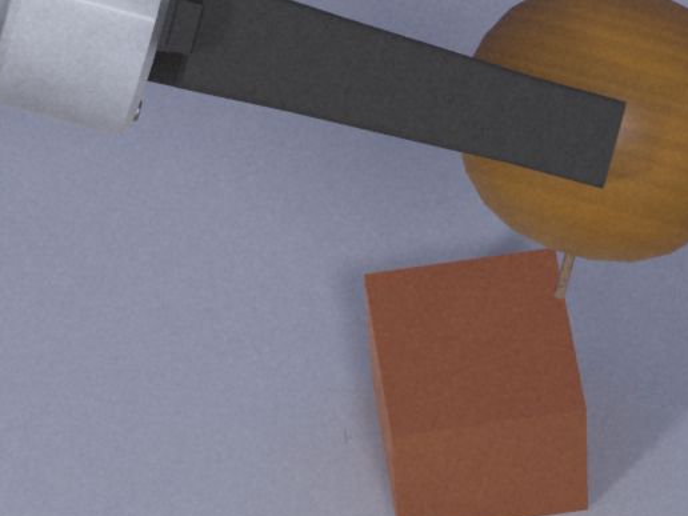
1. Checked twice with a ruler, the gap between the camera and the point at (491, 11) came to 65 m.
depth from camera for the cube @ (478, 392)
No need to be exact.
59 inches
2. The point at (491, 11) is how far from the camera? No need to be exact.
About 65 inches, going by the photo. Is 65 m a typo?
